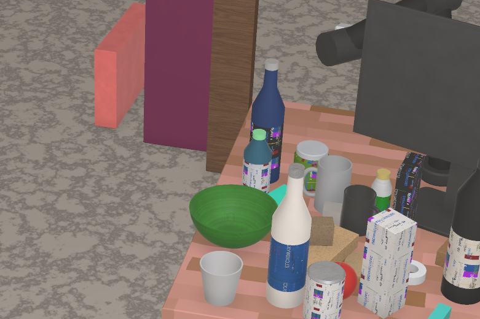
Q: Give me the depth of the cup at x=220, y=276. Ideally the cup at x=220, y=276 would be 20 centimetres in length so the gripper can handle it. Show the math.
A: True size ≈ 10.8 cm
Edge pixels: (221, 251), (221, 305)
Apparent size = 305 - 251 = 54 px
Focal length ≈ 1090 px
Depth = focal length * true size / apparent size = 1090 * 10.8 / 54 = 218.0 cm
